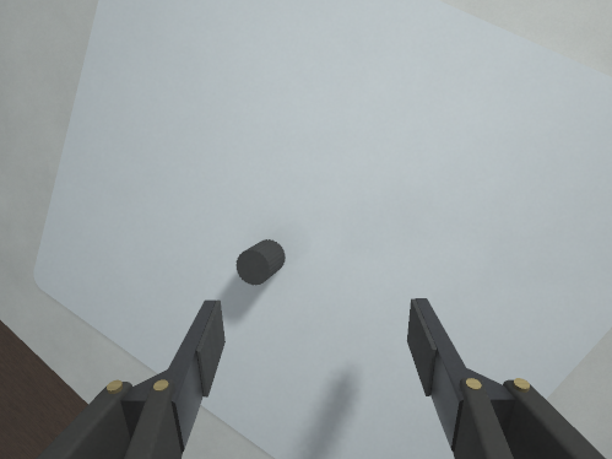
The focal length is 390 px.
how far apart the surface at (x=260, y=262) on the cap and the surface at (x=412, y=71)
4.9 in
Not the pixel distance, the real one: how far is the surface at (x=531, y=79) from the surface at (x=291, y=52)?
4.6 in
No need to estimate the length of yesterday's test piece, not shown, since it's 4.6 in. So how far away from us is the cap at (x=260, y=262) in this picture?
8.5 in
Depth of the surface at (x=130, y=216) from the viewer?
10.6 in
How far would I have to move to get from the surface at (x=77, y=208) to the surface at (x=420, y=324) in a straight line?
9.8 in
